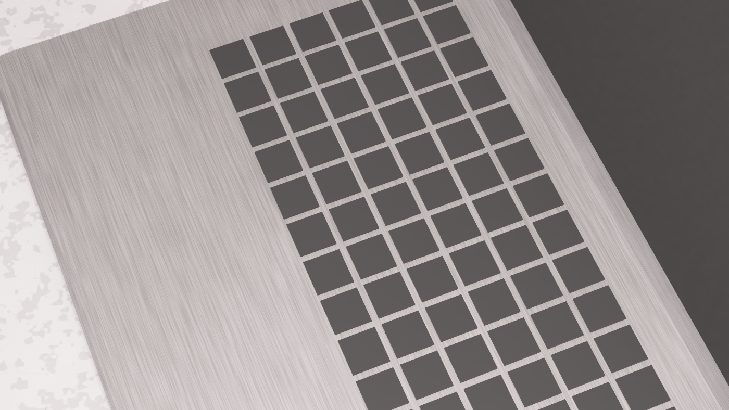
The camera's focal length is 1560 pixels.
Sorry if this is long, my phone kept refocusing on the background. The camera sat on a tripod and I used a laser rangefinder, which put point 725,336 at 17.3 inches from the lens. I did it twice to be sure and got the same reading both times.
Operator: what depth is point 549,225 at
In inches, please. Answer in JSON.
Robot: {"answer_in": 18.5}
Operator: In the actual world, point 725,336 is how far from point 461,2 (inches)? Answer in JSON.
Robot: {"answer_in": 5.7}
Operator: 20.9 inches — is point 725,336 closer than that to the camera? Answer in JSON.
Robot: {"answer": true}
